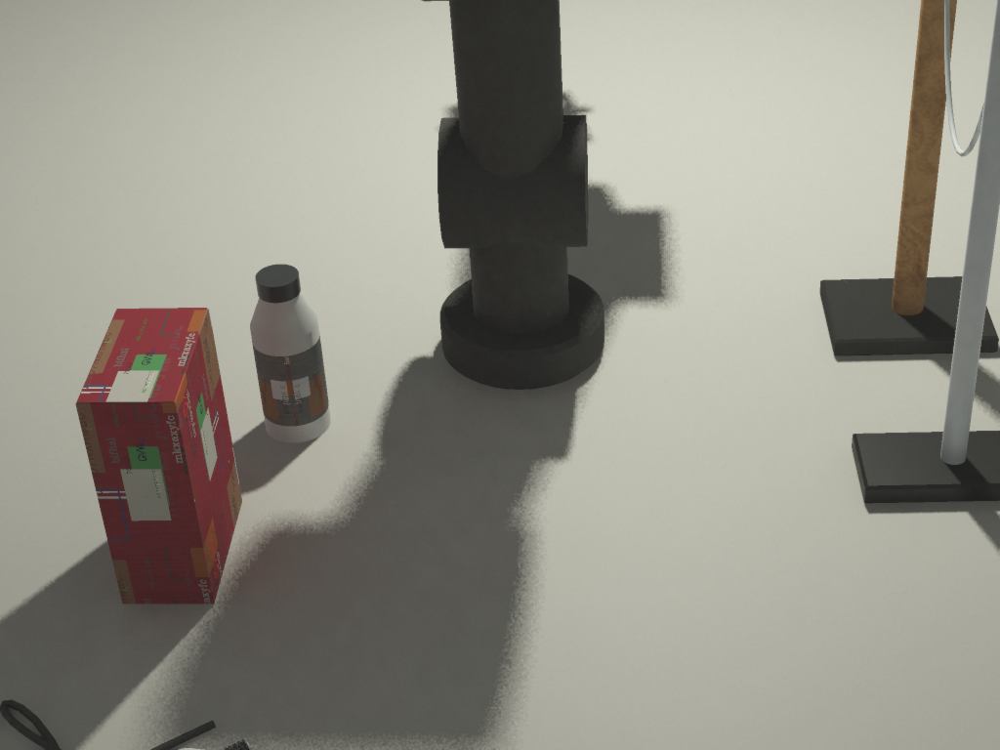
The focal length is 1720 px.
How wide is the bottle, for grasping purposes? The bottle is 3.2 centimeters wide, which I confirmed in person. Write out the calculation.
True size = 3.2 cm (given)
There's nothing to calculate: the width is 3.2 cm.
